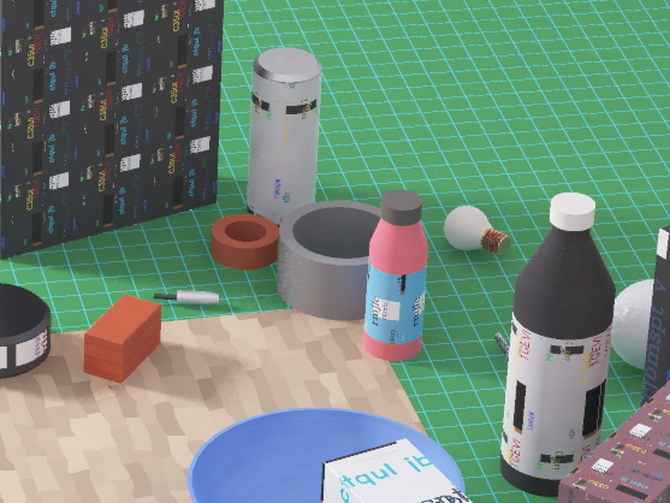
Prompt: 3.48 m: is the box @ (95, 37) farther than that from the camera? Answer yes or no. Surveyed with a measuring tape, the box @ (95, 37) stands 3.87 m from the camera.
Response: yes

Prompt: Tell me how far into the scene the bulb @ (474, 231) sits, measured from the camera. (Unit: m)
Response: approximately 3.97 m

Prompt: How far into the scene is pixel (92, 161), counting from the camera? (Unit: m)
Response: approximately 3.94 m

